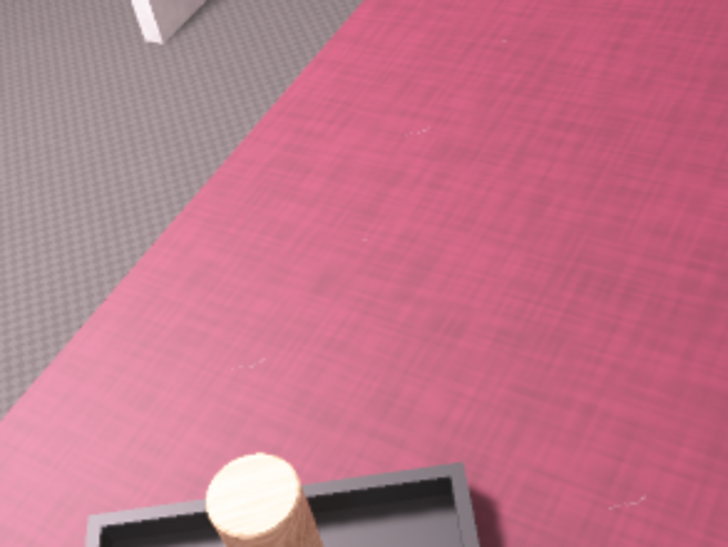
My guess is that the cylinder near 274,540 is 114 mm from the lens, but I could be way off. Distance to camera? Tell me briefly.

Approximately 322 mm.

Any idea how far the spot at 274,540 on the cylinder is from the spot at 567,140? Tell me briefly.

approx 363 mm

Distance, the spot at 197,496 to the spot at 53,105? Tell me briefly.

About 1562 mm.

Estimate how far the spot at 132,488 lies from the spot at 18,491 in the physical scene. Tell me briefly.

Just about 65 mm.

